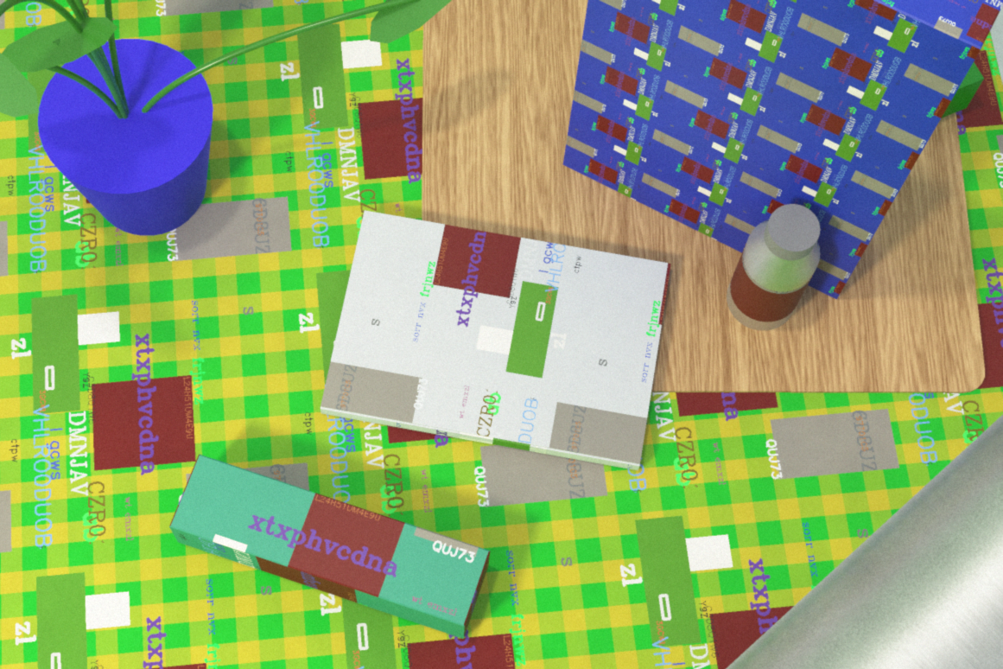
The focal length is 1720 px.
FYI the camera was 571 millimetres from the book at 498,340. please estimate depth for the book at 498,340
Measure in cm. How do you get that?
Depth ≈ 57.1 cm, as given
There's nothing to calculate: the depth is 57.1 cm.
